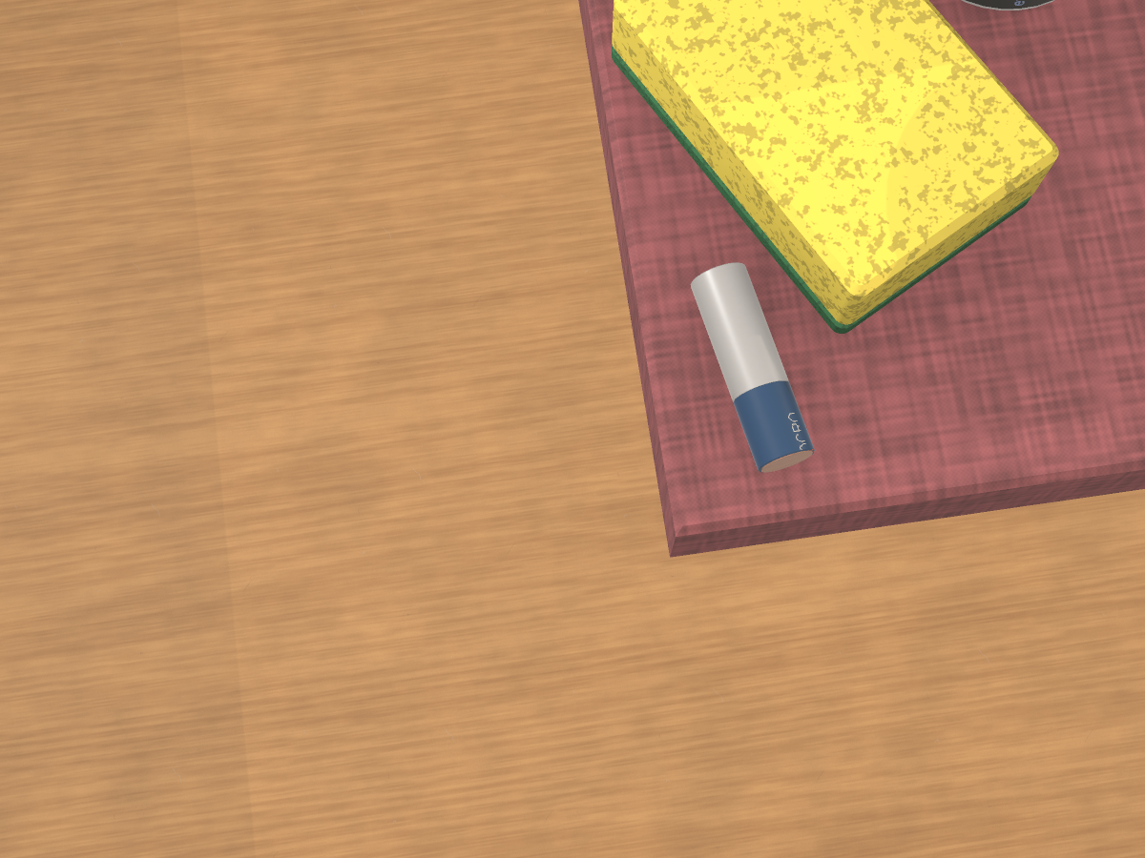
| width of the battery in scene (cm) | 1.4 |
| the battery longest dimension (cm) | 5.1 |
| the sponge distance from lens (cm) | 39.3 |
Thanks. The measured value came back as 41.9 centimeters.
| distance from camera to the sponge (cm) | 41.9 |
